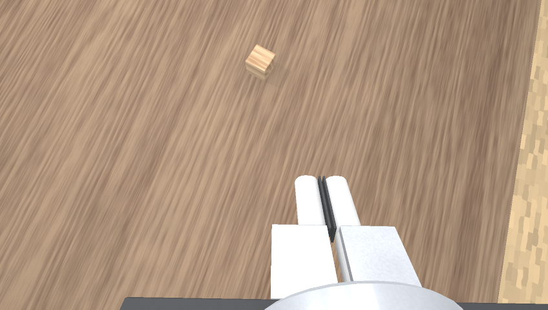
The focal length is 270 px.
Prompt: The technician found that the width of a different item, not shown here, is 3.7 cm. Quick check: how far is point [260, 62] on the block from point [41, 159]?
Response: 31 cm.

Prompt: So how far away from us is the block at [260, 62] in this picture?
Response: 35 cm.

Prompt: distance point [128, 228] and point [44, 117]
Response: 19 cm.

